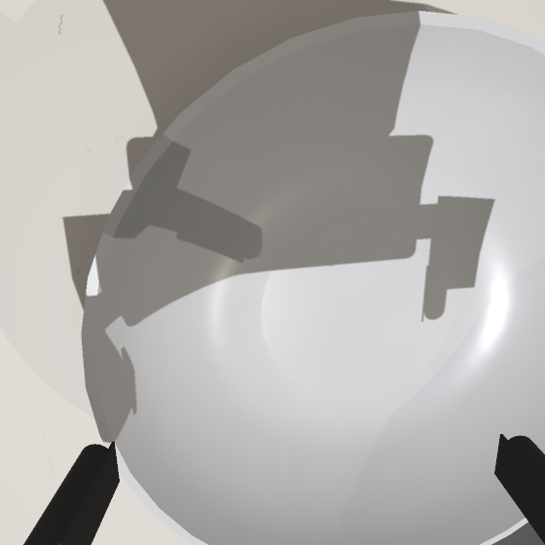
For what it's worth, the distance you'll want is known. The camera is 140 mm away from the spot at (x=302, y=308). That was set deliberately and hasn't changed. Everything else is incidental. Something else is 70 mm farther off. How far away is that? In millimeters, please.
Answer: 210
